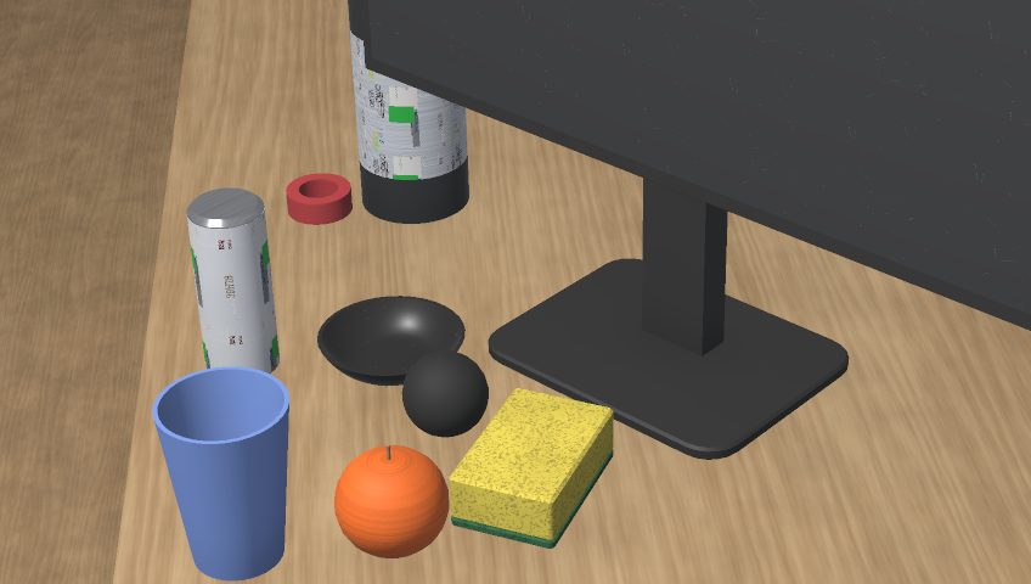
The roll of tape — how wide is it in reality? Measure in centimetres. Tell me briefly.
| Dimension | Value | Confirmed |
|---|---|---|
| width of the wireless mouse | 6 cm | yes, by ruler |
Something like 5 cm.
